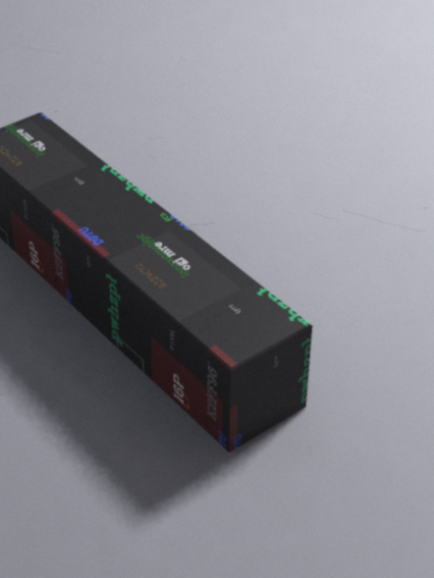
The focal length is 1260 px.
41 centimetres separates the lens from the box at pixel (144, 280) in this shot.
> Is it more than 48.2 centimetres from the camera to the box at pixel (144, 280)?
no
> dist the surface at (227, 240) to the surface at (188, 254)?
6.8 centimetres
